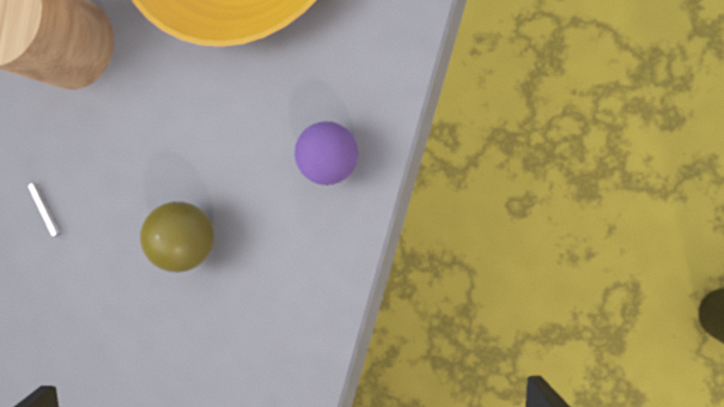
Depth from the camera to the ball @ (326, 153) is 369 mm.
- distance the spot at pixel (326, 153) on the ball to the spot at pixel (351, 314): 102 mm
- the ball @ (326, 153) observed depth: 369 mm
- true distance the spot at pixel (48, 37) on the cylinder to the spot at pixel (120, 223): 126 mm
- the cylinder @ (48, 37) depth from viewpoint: 397 mm
